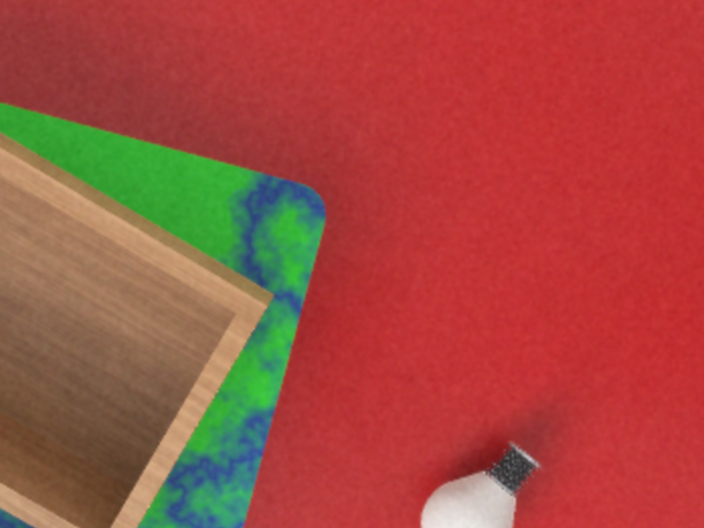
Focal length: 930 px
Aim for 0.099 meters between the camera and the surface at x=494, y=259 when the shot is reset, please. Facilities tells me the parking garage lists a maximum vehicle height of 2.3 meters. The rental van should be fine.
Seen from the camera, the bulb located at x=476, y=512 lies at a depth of 0.302 meters.
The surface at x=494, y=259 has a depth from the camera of 0.33 meters.
